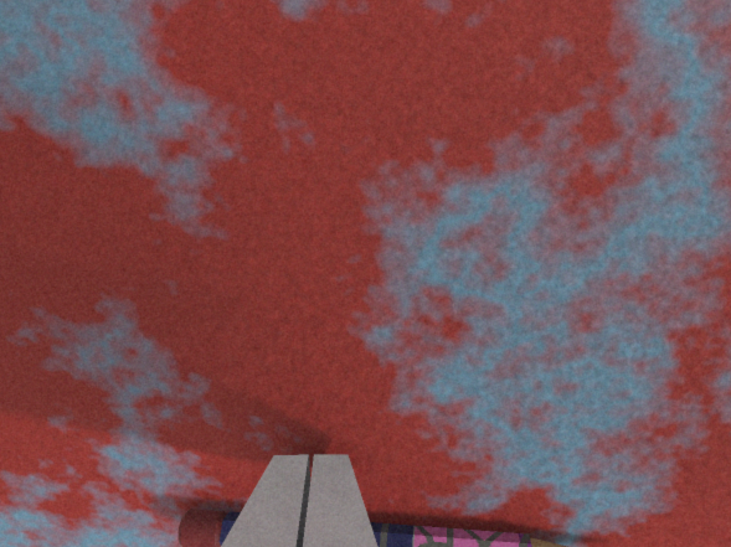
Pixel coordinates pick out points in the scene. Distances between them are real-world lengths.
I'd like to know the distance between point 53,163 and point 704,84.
8.8 cm.
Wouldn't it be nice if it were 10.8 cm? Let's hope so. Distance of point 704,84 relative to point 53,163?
8.8 cm.
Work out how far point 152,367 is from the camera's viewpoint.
12 cm.
